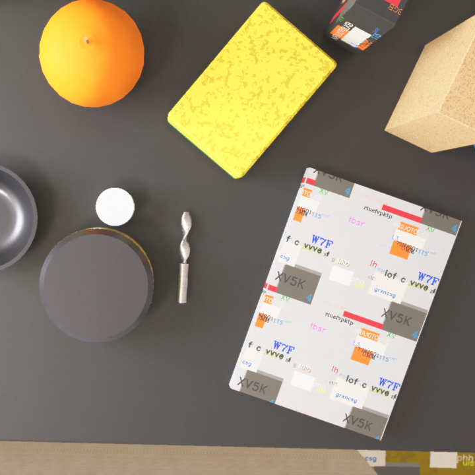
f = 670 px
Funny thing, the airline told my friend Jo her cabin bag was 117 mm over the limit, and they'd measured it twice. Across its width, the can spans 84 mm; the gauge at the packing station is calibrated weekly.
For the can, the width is 84 mm.
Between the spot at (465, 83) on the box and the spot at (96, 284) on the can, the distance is 282 mm.
